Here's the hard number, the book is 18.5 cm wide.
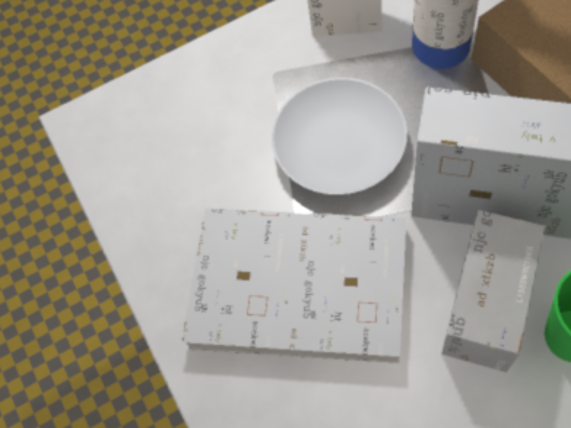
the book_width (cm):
18.5
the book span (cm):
26.6
